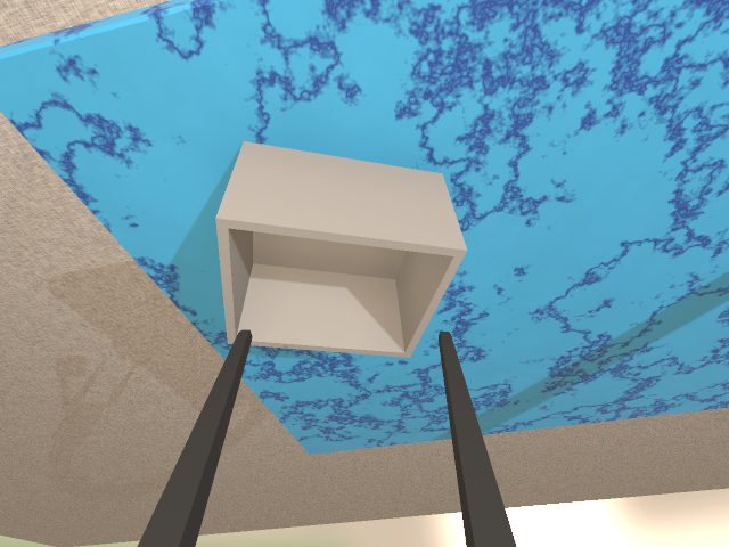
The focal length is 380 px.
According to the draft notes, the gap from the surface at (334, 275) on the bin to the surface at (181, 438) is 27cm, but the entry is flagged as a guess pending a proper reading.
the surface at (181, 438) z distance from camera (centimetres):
229.7
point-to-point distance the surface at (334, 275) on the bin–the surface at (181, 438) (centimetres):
244.4
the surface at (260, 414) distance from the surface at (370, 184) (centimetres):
211.2
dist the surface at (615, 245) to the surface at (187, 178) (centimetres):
34.1
